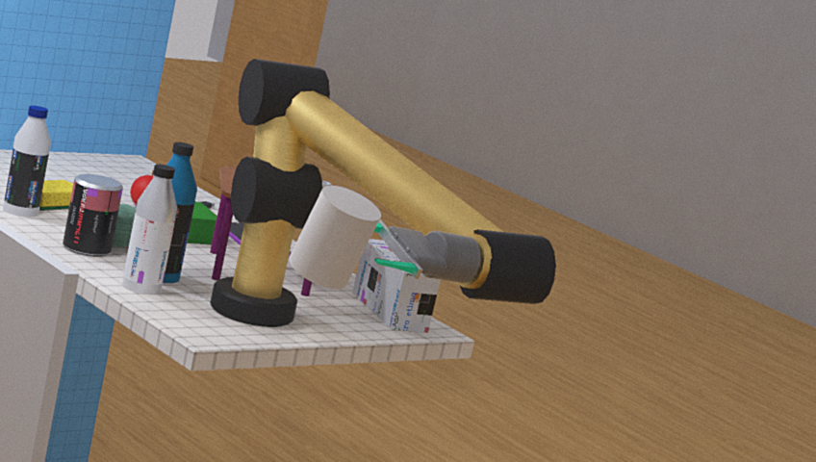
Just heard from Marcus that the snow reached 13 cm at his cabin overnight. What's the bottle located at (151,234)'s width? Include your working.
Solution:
Distance: about 277.6 cm
Opposite edges: (133, 225), (171, 232)
Apparent size = sqrt((171 - 133)^2 + (232 - 225)^2) = 39 px
Focal length: about 1940 px
Physical size = distance * apparent size / focal length = 277.6 * 39 / 1940 = 5.6 cm
